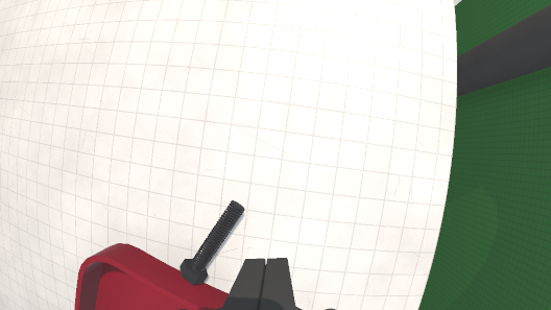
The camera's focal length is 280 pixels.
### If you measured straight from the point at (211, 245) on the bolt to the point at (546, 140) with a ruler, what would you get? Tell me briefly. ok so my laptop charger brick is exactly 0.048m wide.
The distance is about 0.541m.

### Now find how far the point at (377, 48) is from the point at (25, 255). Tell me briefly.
Approximately 0.341m.

